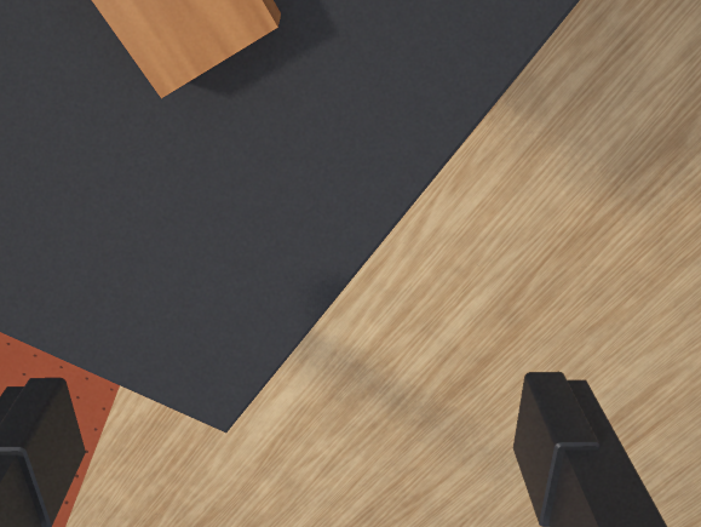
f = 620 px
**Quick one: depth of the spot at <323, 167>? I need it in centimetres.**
20.1 cm

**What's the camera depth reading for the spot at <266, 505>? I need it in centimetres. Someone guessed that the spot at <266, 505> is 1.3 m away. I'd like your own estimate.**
137.5 cm

